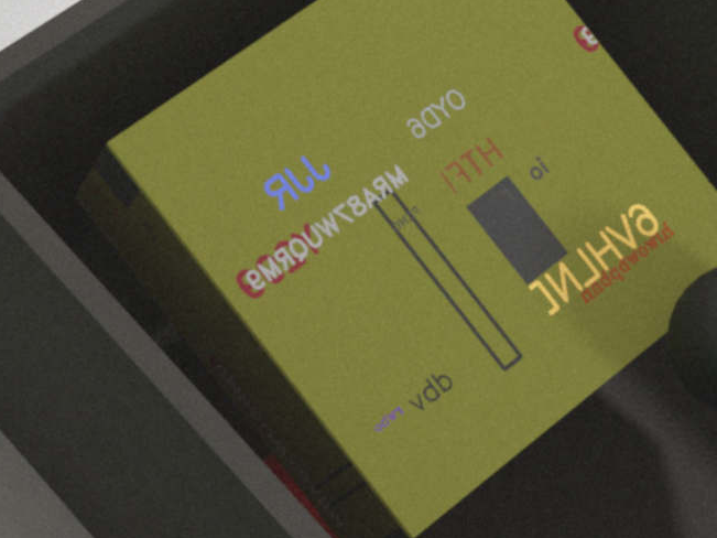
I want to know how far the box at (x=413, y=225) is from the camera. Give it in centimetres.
Estimated at 83.9 cm.
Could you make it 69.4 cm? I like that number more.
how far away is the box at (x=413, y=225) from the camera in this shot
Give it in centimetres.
The depth is 83.9 cm.
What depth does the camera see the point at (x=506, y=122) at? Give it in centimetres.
Maybe 86.3 cm.
